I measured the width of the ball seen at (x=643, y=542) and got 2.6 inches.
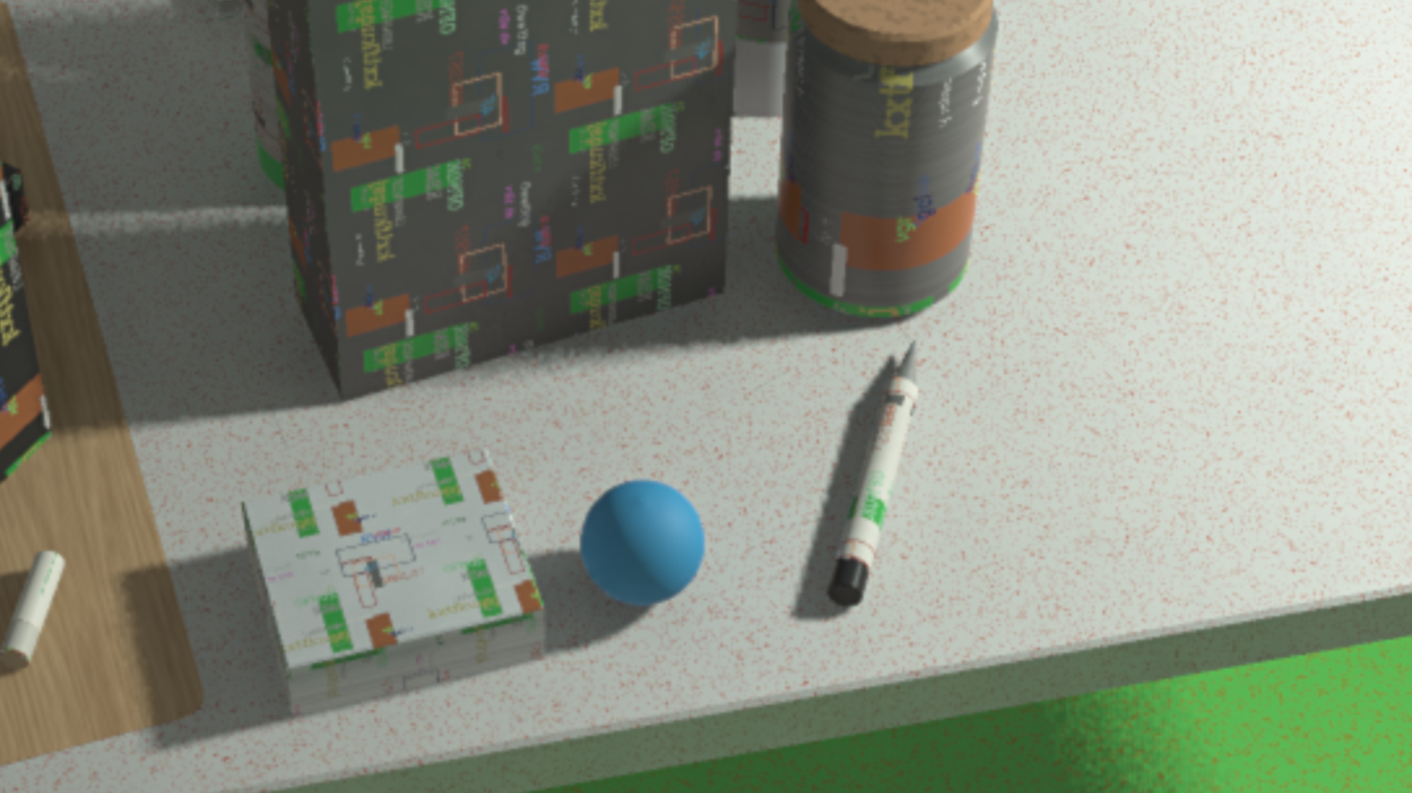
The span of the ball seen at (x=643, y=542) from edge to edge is 2.6 inches.
